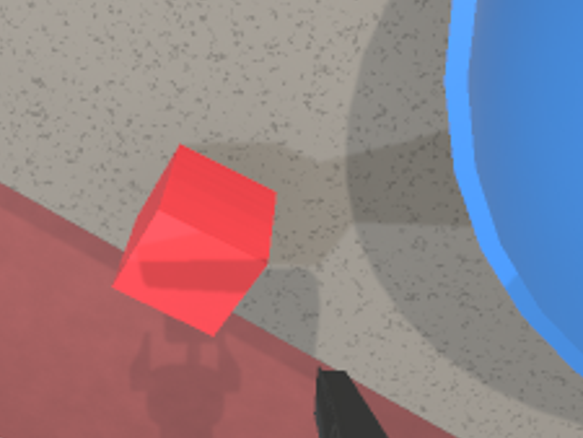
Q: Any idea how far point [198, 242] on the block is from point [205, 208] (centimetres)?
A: 0.9
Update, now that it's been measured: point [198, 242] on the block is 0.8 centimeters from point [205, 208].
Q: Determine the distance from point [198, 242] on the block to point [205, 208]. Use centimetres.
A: 0.8
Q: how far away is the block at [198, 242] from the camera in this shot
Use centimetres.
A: 16.1
